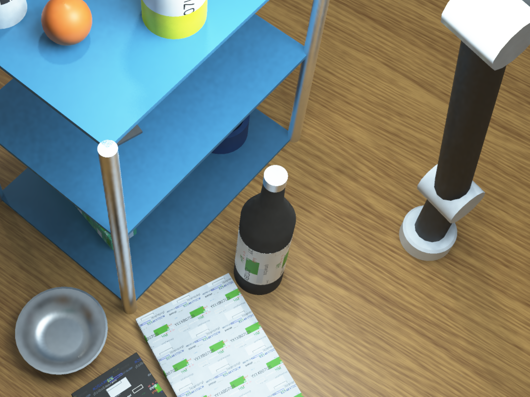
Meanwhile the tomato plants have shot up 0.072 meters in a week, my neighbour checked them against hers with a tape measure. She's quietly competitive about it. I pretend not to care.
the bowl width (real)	0.135 meters
